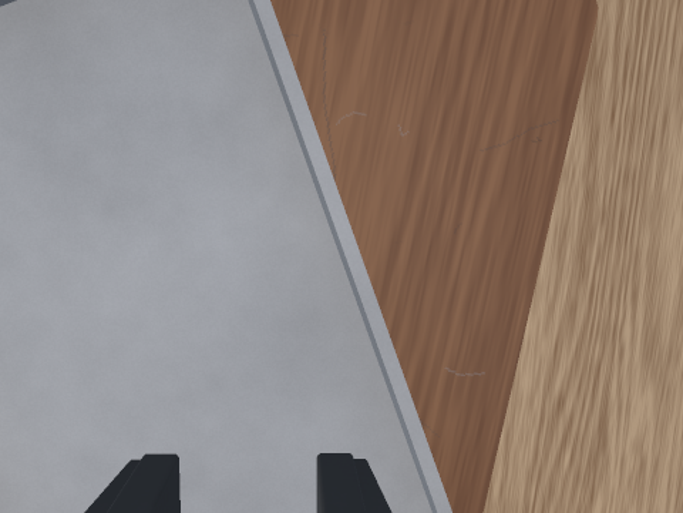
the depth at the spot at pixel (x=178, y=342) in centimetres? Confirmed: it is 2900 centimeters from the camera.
Roughly 16.8 centimeters. The 2900 centimeters figure must have the wrong number or unit.
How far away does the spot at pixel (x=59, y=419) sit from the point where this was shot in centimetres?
About 16.6 centimeters.
